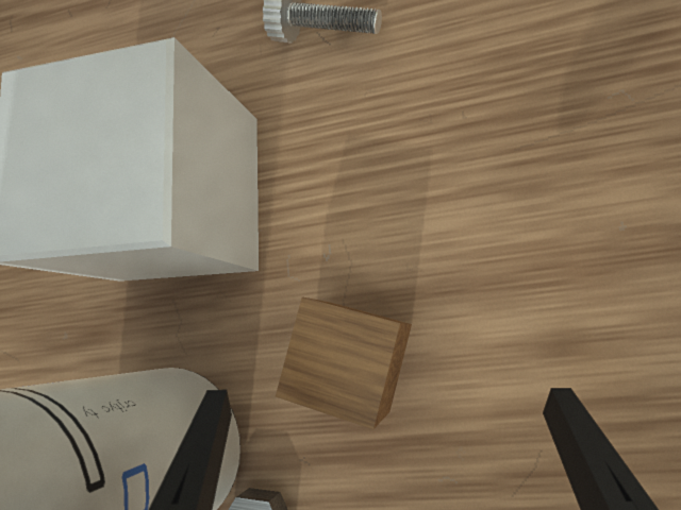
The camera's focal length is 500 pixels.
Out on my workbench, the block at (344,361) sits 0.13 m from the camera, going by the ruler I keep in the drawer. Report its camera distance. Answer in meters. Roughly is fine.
0.13

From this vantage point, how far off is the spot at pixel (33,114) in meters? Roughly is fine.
0.13

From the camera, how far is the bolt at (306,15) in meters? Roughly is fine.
0.17

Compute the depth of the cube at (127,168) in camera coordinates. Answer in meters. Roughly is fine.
0.12

